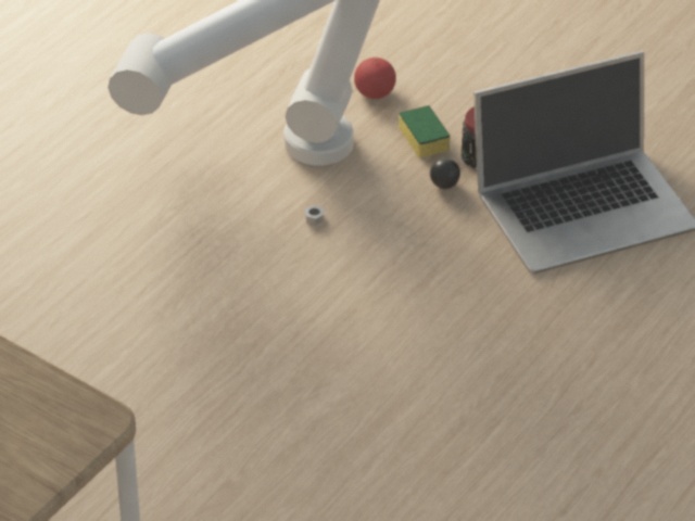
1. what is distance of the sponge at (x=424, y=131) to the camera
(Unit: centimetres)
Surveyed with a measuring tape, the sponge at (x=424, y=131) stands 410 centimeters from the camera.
410 centimeters.
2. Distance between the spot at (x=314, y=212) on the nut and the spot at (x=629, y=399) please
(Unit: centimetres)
69 centimeters.
